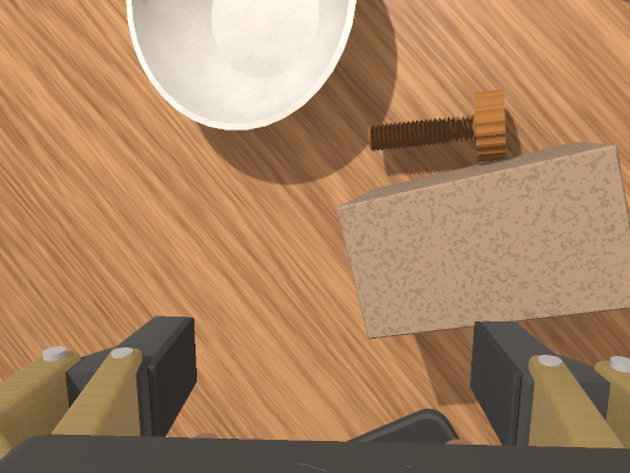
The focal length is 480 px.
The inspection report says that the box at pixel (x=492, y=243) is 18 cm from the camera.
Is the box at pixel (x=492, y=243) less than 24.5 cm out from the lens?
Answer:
yes
